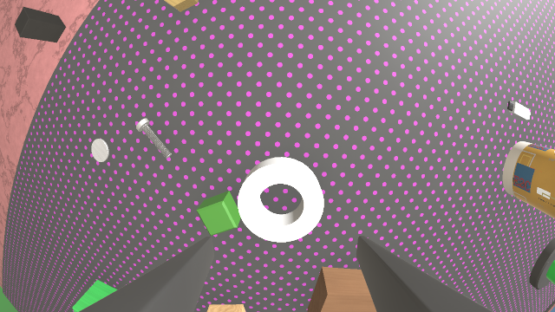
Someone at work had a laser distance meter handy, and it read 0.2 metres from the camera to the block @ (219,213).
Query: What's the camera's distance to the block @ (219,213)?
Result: 0.2 metres.
